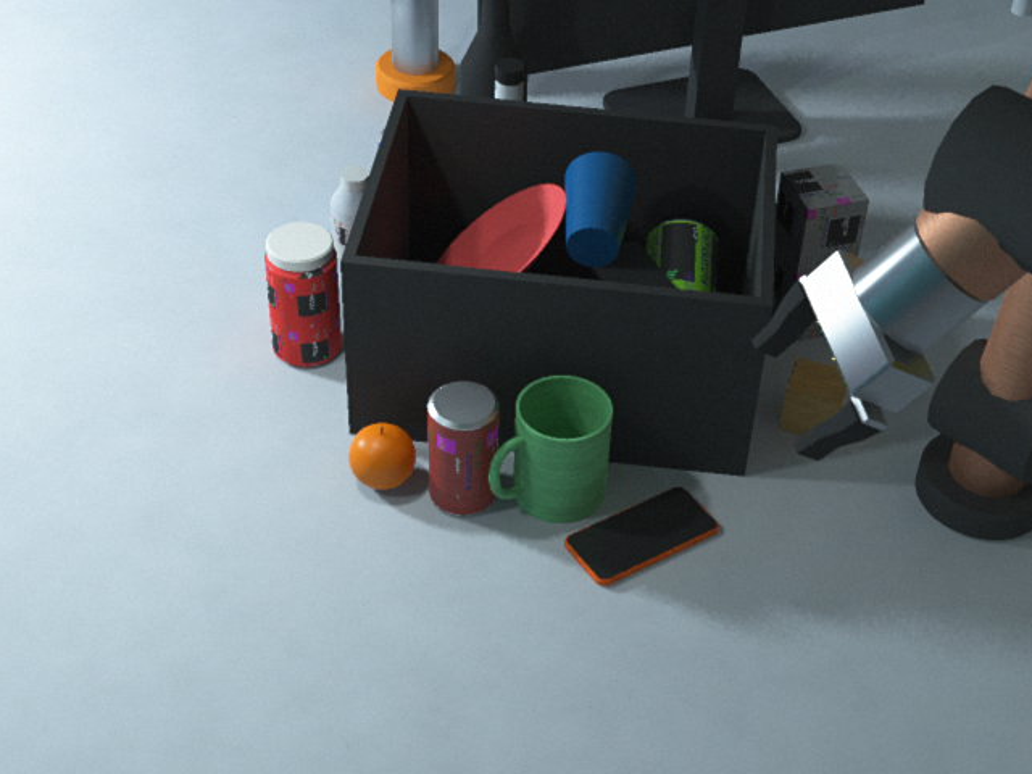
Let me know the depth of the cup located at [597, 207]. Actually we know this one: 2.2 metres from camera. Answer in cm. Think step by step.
Distance from the camera = 220.0 cm (your figure)
There's nothing to calculate: the depth is 220.0 cm.
